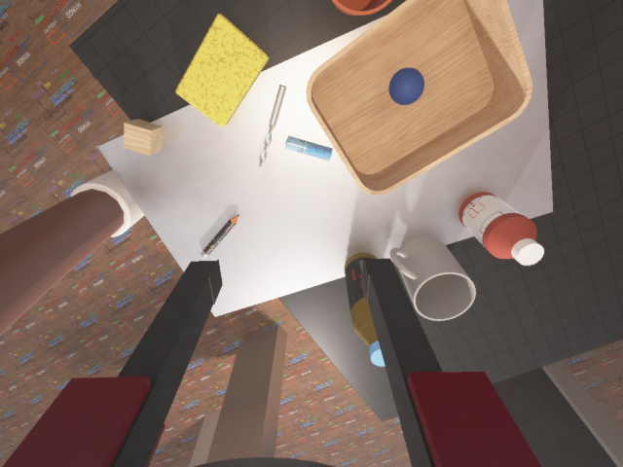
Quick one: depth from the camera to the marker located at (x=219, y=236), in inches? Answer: 20 inches
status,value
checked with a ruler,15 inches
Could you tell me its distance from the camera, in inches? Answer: 15 inches
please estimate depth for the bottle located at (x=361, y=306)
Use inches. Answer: 12.4 inches
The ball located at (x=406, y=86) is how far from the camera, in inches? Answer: 11.1 inches
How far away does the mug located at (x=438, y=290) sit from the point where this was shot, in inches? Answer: 15.2 inches
